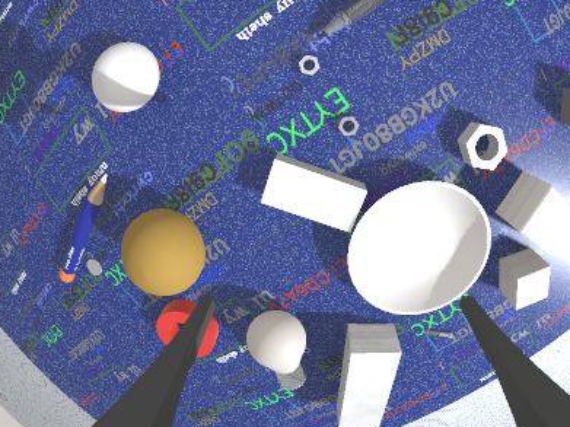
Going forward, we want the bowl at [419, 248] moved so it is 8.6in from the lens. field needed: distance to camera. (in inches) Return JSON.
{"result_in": 9.9}
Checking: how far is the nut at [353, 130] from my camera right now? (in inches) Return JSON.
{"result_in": 8.7}
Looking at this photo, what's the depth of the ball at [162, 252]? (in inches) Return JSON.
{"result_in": 8.4}
